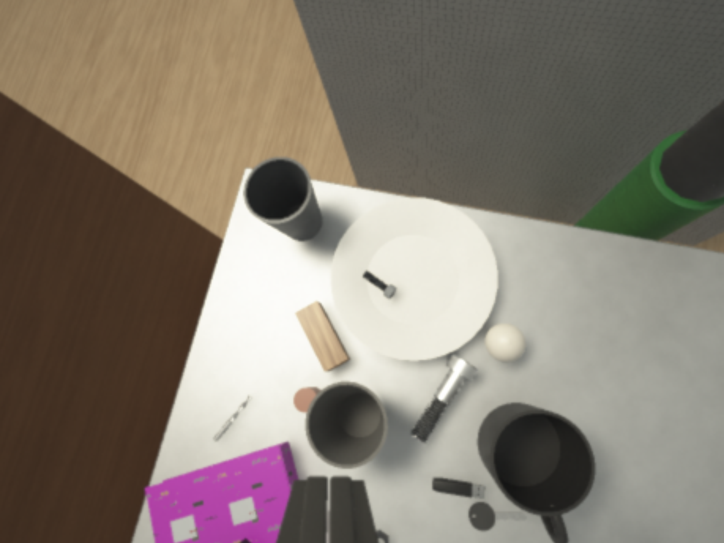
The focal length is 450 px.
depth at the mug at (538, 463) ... 0.45 metres
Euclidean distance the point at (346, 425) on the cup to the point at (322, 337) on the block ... 0.098 metres
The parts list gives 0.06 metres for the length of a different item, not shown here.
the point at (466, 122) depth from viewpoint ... 0.82 metres
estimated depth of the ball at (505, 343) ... 0.444 metres
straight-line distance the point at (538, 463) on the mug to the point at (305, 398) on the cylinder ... 0.243 metres
